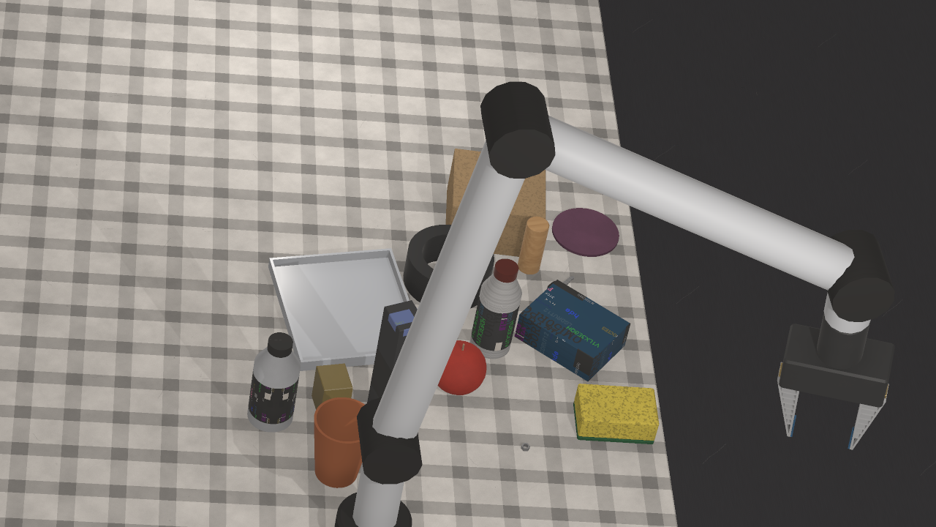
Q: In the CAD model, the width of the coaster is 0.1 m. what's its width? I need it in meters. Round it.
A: 0.1
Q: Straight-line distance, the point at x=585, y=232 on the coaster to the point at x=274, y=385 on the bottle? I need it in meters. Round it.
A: 0.6
